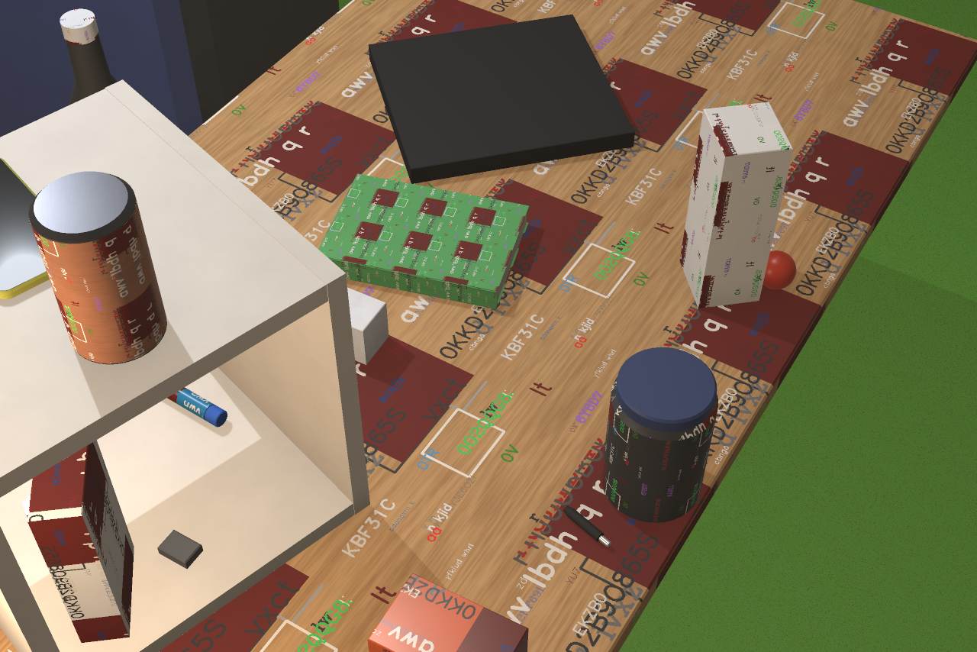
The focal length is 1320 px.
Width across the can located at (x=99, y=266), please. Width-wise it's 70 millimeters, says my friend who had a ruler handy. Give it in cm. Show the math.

True size ≈ 7.0 cm (from the question)
So the width is 7.0 cm.
